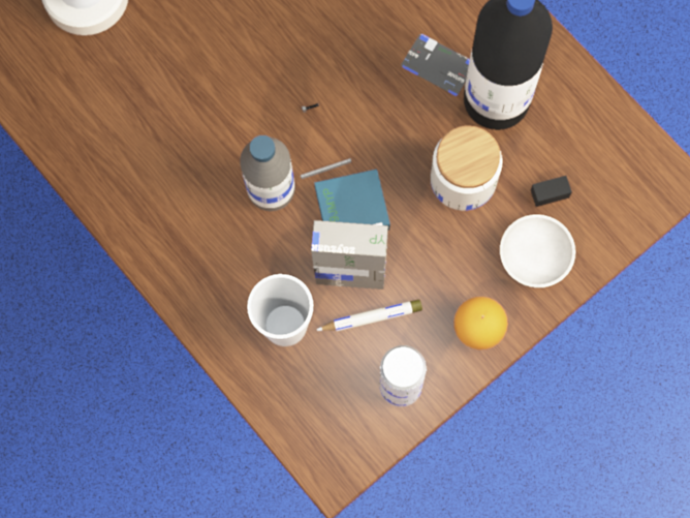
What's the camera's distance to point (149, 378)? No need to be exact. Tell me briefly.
Maybe 2.6 metres.
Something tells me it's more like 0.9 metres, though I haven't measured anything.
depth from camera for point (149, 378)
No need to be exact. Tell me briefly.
Roughly 2.6 metres.
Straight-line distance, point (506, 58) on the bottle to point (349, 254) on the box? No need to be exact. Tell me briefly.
Estimated: 0.3 metres.
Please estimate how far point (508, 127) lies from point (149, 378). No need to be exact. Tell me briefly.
Straight line: 1 metre.
